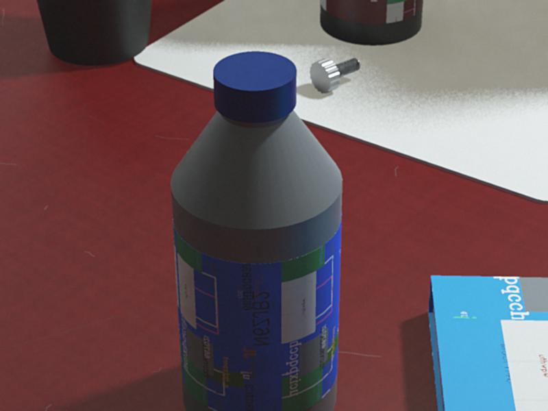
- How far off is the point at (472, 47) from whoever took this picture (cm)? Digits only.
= 82
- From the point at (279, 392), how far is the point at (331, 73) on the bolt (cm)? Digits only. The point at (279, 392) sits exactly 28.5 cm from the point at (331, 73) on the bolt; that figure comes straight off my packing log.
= 28.5
